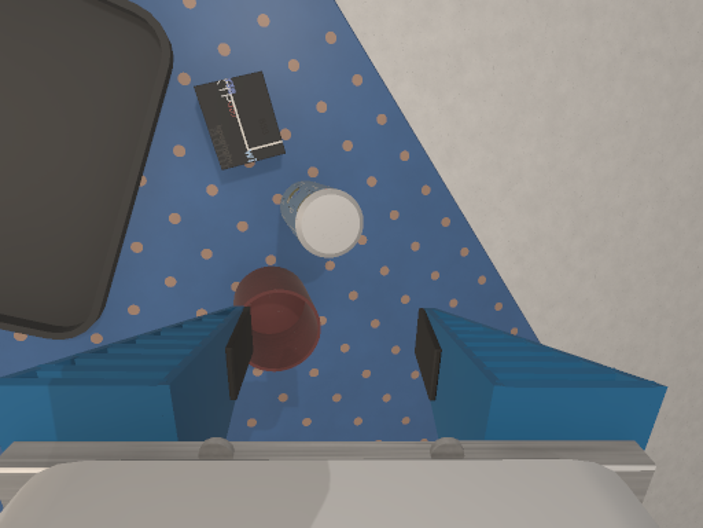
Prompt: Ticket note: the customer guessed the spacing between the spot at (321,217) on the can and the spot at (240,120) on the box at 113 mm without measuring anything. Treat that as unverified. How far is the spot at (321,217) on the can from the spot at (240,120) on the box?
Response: Approx. 133 mm.

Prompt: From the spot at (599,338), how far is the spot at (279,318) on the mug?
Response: Approx. 1790 mm.

